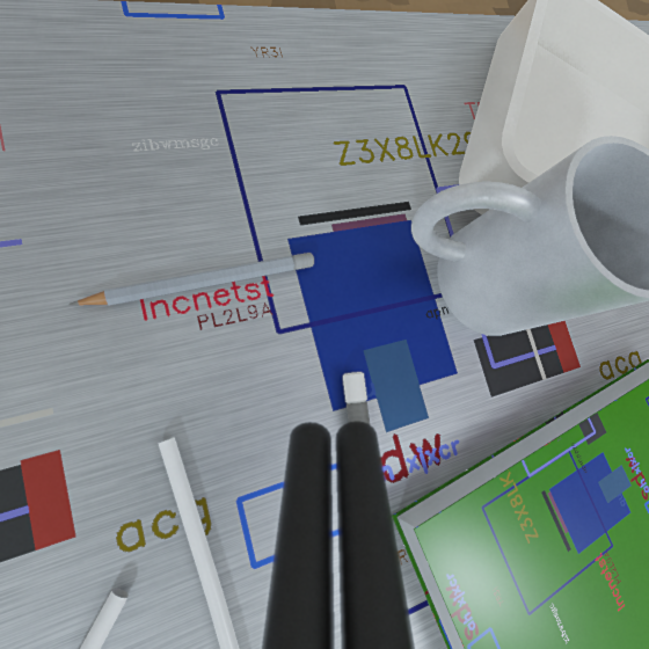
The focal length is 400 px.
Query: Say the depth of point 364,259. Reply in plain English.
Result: It's about 0.213 m away.
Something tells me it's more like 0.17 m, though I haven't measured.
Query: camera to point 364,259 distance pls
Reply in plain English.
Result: Maybe 0.213 m.
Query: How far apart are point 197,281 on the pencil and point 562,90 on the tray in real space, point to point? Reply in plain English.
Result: Somewhere around 0.278 m.
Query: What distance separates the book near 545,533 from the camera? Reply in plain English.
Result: Looks like 0.187 m.
